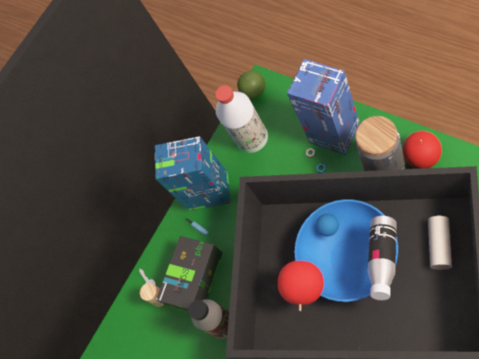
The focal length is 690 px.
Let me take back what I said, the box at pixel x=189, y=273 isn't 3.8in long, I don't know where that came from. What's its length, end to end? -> 4.7in
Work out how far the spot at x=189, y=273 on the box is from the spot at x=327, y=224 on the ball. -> 10.1in
